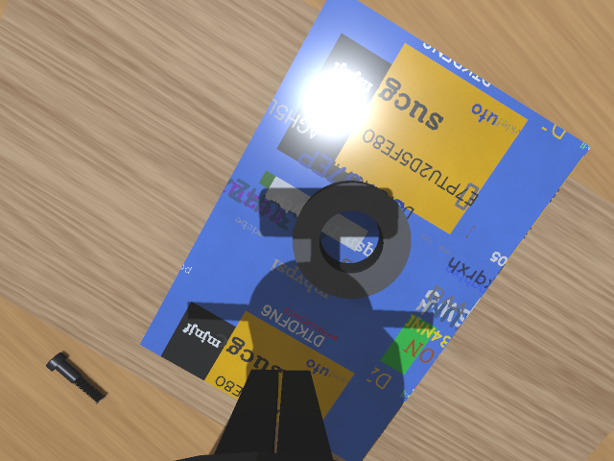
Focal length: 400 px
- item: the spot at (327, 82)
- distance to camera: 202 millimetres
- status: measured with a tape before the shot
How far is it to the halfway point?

101 millimetres

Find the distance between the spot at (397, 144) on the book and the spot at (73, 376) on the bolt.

Approximately 261 millimetres

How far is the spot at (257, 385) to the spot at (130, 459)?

Approximately 269 millimetres

